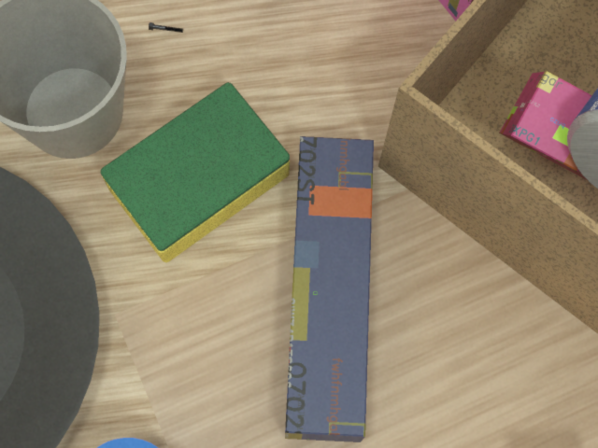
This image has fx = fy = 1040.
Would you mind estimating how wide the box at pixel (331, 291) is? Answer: About 1.7 inches
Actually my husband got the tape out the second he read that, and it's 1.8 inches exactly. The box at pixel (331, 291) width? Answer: 1.8 inches
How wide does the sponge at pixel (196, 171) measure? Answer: About 2.8 inches
